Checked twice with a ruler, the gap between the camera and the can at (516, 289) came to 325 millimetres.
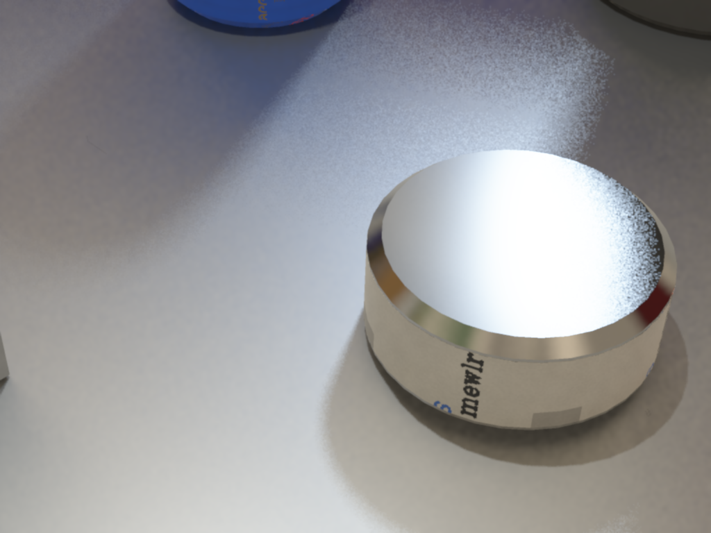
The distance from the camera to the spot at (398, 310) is 325 millimetres.
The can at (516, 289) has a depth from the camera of 325 millimetres.
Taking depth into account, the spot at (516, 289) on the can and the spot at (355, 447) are 55 millimetres apart.
